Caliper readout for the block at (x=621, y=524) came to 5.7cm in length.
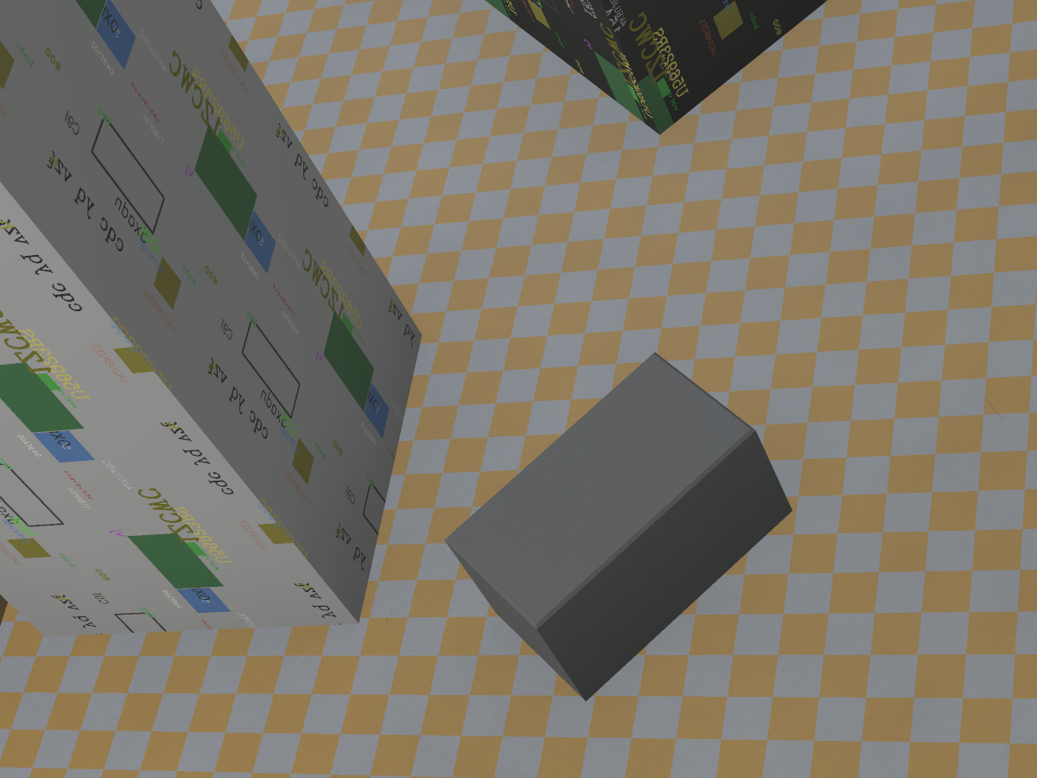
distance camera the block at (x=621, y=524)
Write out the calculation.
Actual size ≈ 5.7 cm (from the question)
Edges: (509, 626), (736, 416)
Apparent size = √((736 - 509)² + (626 - 416)²) = 309 px
Focal length ≈ 2100 px
Depth = focal length · actual size / apparent size = 2100 · 5.7 / 309 = 38.7 cm
